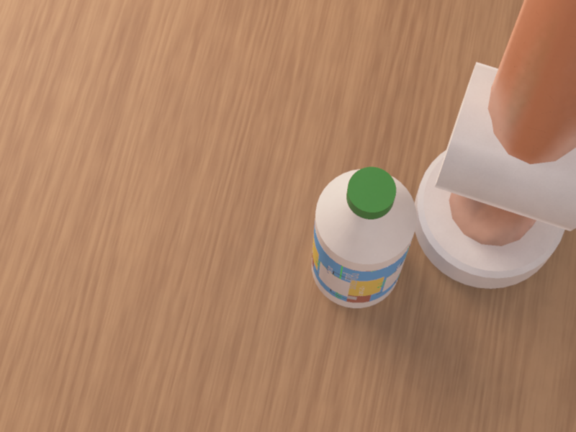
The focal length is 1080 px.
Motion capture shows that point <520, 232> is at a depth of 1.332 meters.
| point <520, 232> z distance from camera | 1.332 meters |
